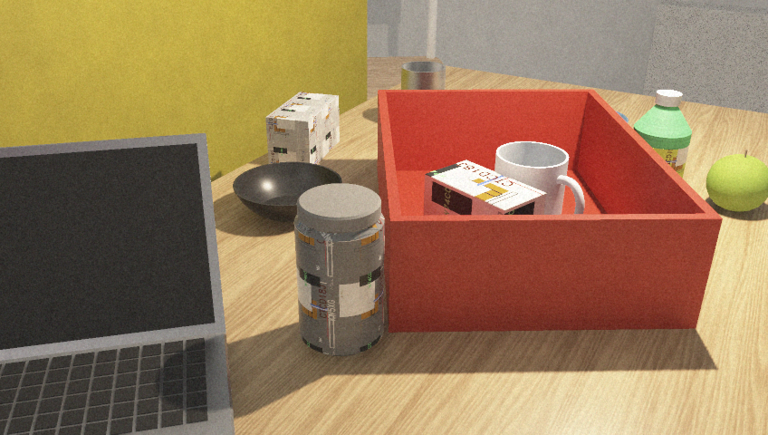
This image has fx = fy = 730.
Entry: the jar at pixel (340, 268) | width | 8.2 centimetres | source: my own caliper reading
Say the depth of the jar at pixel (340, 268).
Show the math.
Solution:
True size = 8.2 cm (given)
Endpoints: (296, 269), (383, 269)
Size in the image = 383 − 296 = 87 px
Depth = focal length × true size / size in the image = 730 × 8.2 / 87 = 68.8 cm
